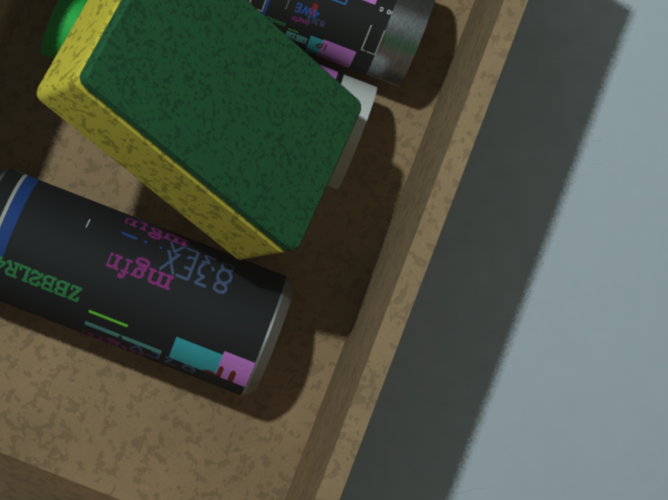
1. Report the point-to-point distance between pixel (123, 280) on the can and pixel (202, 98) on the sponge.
102 millimetres
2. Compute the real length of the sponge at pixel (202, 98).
115 millimetres
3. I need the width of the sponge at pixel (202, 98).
78 millimetres
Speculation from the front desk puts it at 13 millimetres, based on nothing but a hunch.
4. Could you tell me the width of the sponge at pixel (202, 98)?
78 millimetres
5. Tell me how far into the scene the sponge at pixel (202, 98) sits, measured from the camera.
632 millimetres
